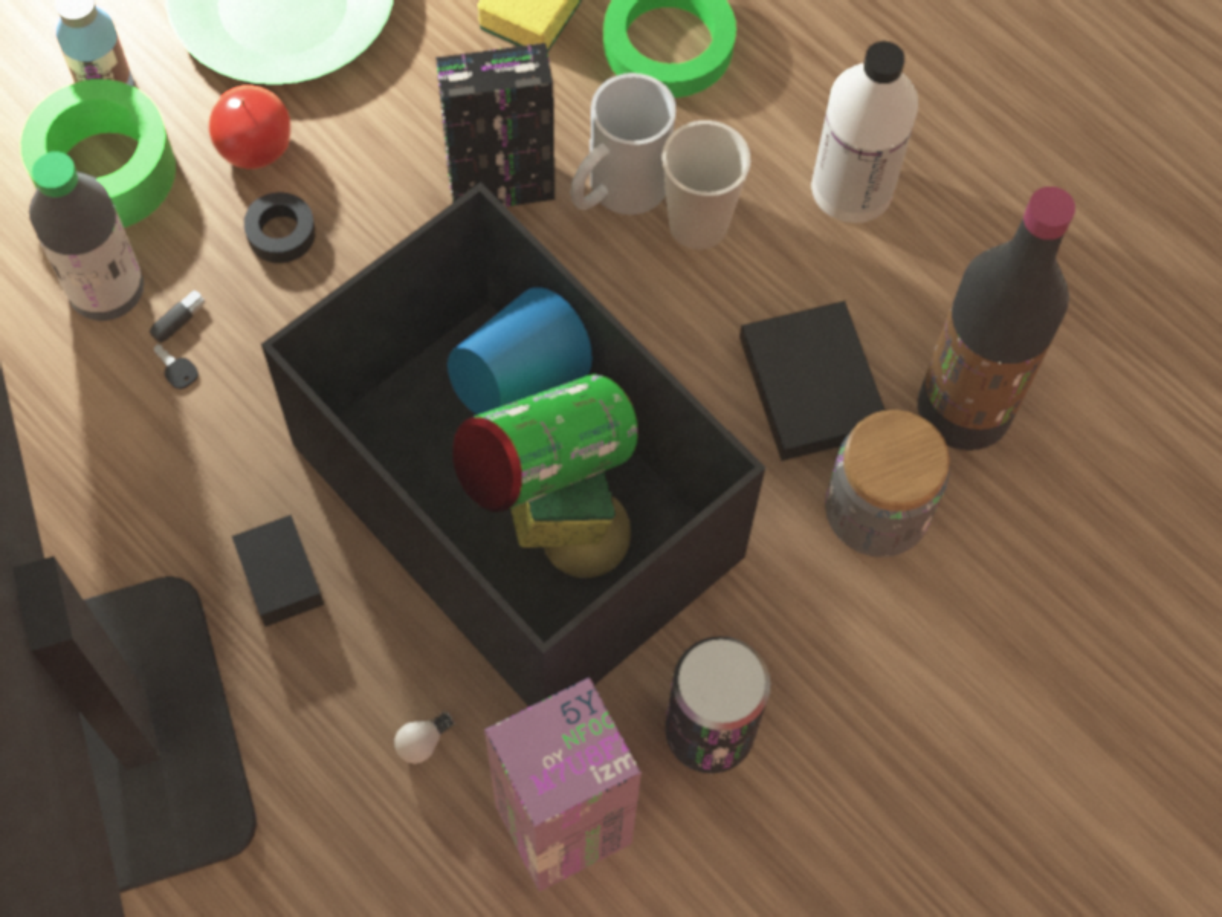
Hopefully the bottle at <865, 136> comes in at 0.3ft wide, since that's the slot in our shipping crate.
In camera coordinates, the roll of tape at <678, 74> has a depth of 5.3ft.
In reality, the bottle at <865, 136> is 0.2ft wide.
